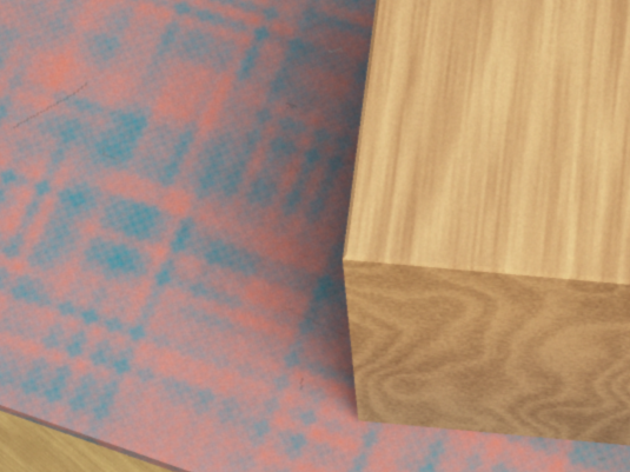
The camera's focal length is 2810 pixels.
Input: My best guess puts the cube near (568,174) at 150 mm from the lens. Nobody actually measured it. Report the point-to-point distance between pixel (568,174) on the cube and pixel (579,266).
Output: Roughly 14 mm.
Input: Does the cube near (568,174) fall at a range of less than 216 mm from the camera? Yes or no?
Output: No.
